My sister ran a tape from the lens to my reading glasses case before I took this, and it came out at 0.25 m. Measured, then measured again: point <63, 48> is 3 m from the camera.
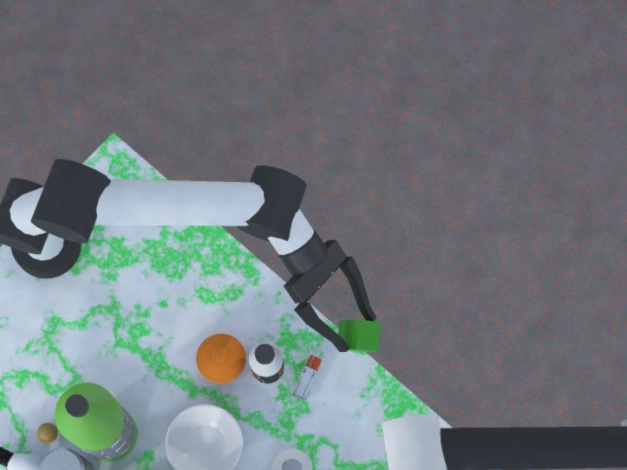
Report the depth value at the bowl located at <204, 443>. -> The depth is 1.97 m.
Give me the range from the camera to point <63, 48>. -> 3 m, as you mentioned.
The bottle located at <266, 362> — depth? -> Depth: 1.88 m.
